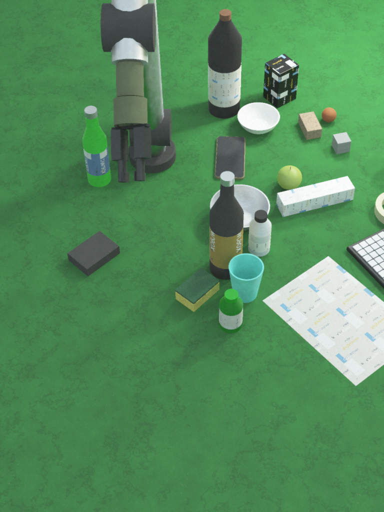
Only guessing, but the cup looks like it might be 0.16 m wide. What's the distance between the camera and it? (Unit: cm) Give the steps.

True size: about 6.9 cm
Edges: (231, 280), (261, 275)
Size in the image = sqrt((261 - 231)^2 + (280 - 275)^2) = 30 px
Focal length: about 910 px
Depth = focal length * true size / size in the image = 910 * 6.9 / 30 = 209.3 cm
